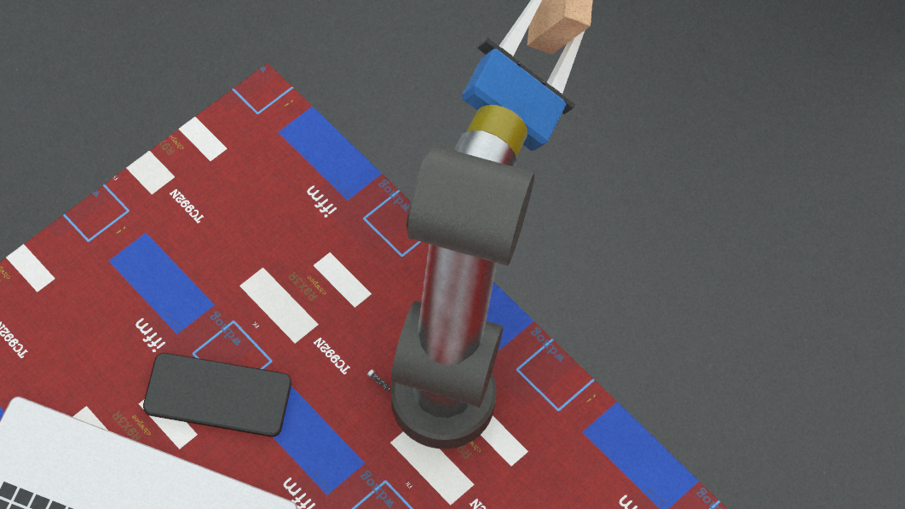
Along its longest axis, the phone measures 15 cm.
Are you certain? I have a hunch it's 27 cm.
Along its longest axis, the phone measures 15 cm.
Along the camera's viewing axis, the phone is 181 cm out.
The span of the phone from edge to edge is 7 cm.
